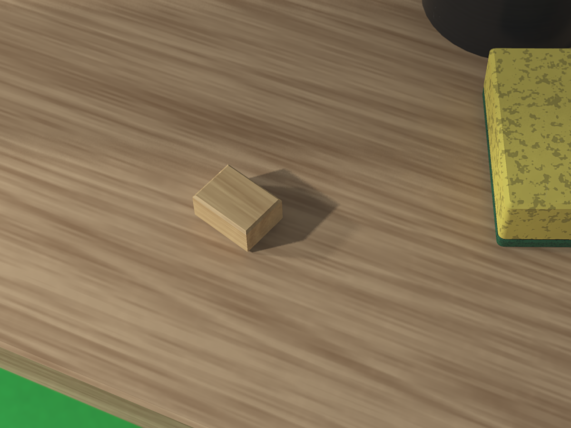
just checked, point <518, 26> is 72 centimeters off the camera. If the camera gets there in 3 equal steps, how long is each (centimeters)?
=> 24cm
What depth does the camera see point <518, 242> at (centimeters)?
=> 66.1cm
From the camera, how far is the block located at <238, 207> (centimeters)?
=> 66.1cm
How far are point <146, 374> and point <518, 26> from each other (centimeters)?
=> 31cm
